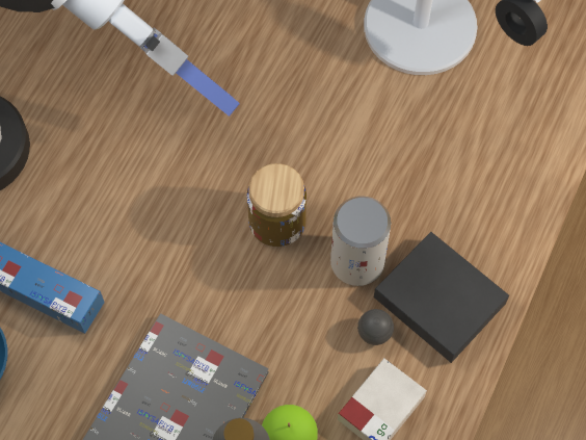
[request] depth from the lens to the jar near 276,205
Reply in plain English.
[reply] It's roughly 1.43m from the lens.
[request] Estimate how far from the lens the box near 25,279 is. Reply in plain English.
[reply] It's about 1.45m away.
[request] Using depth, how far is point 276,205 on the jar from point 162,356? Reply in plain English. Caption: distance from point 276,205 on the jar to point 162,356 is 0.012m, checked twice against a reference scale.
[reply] It looks closer to 0.22m, so I'd double-check that 0.012m.
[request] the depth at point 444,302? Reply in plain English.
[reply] Around 1.45m.
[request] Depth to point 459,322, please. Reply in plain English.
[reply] Maybe 1.44m.
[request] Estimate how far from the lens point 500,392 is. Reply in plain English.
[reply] Point 500,392 sits about 2.09m away.
